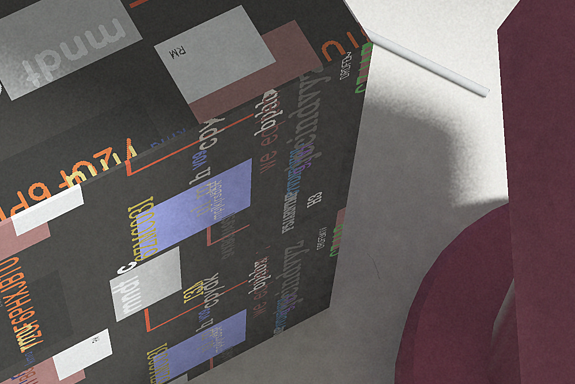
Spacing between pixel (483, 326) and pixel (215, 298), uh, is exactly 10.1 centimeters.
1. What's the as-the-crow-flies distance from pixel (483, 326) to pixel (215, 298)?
10.1 centimeters
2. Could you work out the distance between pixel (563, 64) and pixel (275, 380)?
21.9 centimeters
